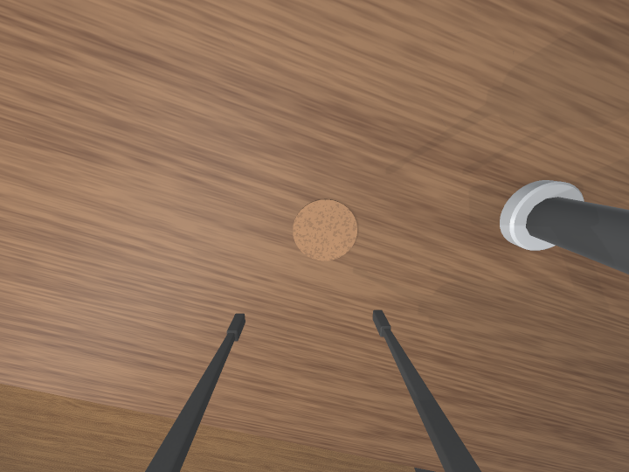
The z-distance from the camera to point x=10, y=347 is 15.1 inches.
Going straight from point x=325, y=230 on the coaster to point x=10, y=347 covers 21.8 inches.
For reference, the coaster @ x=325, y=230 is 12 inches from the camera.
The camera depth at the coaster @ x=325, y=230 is 12 inches.
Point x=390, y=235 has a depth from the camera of 12.3 inches.
